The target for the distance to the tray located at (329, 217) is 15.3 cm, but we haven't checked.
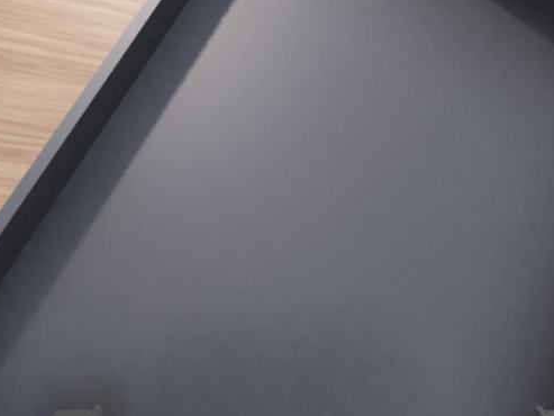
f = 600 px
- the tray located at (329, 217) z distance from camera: 14.9 cm
